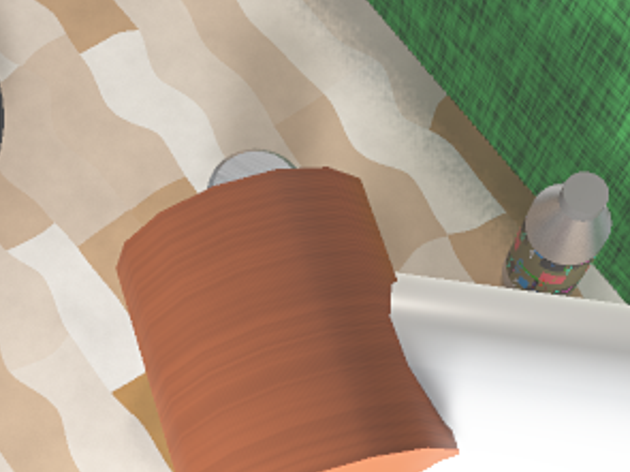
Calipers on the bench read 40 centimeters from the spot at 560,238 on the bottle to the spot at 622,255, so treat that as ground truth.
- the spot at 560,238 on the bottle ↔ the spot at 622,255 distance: 40 centimeters.
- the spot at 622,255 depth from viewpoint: 141.1 centimeters.
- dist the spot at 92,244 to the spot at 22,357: 10.9 centimeters.
